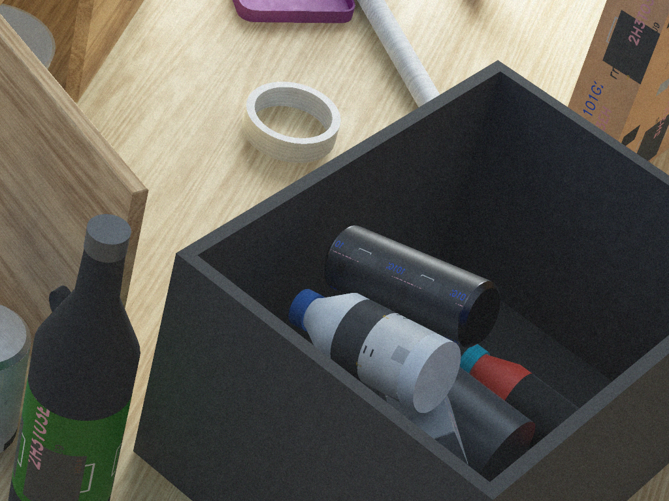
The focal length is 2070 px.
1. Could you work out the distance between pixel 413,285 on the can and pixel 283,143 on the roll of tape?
0.44 metres
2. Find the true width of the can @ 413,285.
0.05 metres
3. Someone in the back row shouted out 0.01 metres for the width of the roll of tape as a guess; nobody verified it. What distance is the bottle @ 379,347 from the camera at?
1.52 metres
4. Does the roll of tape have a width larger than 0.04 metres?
yes
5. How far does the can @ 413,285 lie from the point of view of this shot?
1.54 metres
